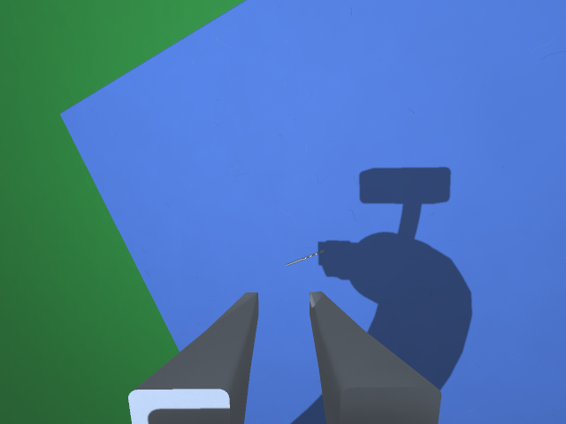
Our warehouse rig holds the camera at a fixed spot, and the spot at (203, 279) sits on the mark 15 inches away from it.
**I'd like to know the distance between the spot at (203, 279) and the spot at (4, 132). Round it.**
79 inches

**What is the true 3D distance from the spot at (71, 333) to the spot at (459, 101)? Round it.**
101 inches

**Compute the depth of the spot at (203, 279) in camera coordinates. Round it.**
15 inches

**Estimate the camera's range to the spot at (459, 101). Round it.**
10 inches

